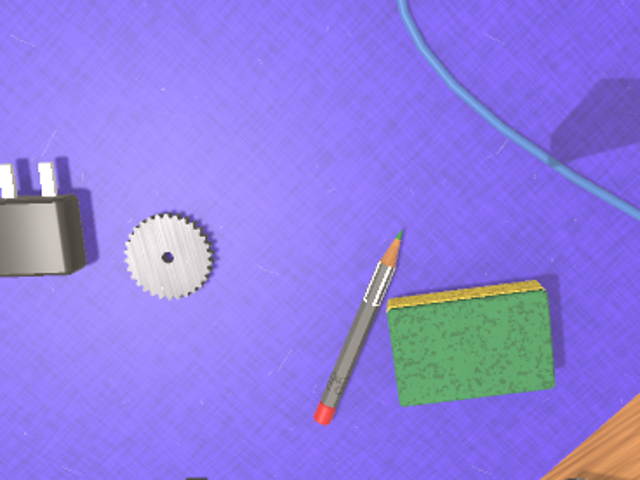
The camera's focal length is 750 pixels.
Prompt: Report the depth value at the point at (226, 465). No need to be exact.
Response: The depth is 46 centimeters.

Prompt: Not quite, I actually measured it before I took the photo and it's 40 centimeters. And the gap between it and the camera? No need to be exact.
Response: Depth: 40 centimeters.

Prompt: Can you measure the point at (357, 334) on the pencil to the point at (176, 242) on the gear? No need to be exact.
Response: 10 centimeters

